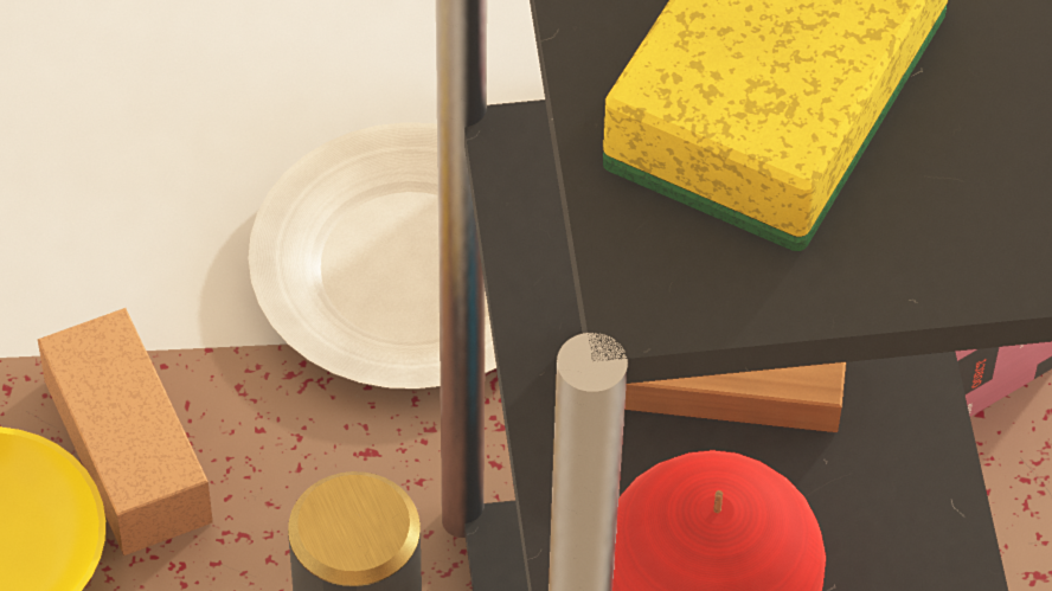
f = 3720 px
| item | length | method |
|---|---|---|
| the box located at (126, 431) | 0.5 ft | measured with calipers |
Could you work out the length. 0.5 ft
